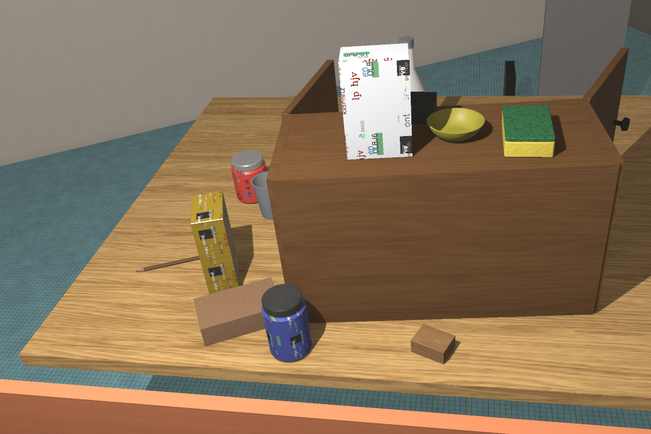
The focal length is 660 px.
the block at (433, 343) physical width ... 2.5 inches
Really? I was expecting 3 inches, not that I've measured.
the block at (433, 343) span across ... 2.5 inches
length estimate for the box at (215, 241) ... 7 inches
